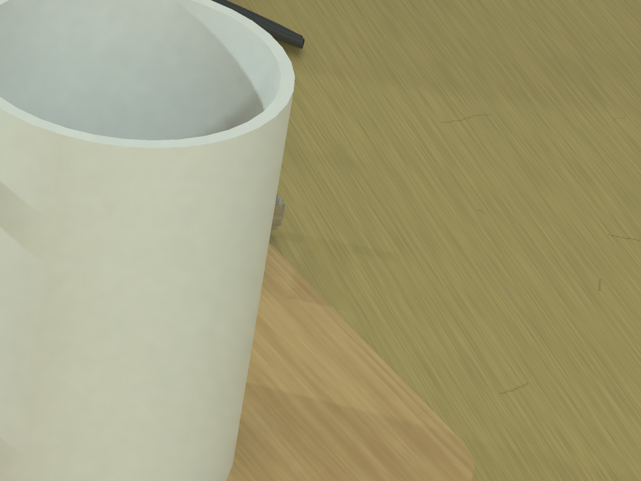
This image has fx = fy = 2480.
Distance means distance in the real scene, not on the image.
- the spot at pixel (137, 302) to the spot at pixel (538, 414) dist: 14 centimeters
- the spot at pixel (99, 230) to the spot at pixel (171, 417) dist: 5 centimeters
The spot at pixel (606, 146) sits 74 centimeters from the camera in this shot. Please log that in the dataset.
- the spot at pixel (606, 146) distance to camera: 74 centimeters
